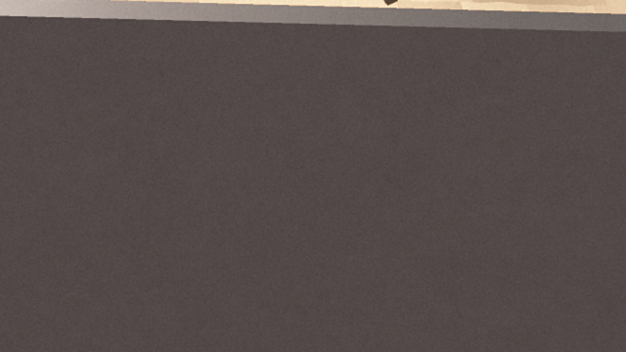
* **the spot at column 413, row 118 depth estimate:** 179 centimeters
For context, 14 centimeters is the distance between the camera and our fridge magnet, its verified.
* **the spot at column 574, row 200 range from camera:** 184 centimeters
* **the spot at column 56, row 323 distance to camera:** 188 centimeters
